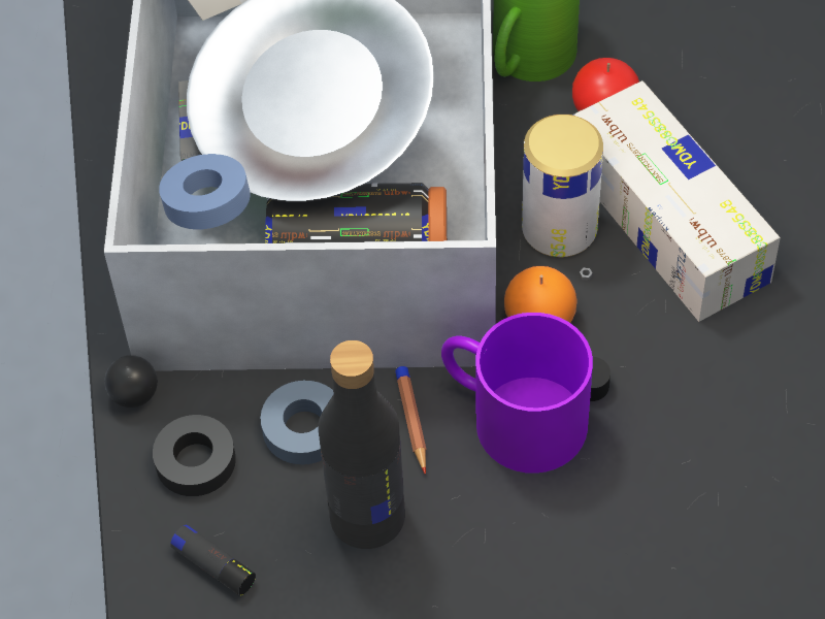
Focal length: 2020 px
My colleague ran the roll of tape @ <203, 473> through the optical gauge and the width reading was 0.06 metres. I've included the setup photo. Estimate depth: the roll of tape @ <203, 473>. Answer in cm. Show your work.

Physical size = 6.0 cm (from the question)
Edge pixels: (155, 466), (233, 444)
Size in pixels = sqrt((233 - 155)^2 + (466 - 444)^2) = 81 px
Distance = focal length * physical size / size in pixels = 2020 * 6.0 / 81 = 149.6 cm
